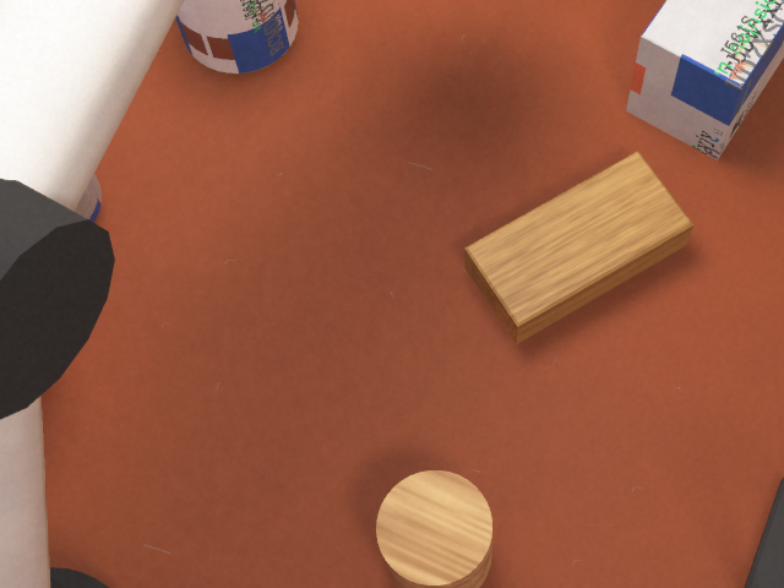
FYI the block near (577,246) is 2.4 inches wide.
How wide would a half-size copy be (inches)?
1.2
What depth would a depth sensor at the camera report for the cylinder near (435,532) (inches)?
25
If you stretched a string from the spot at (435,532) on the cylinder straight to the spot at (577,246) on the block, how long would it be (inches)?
7.4
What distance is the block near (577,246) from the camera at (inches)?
28.8
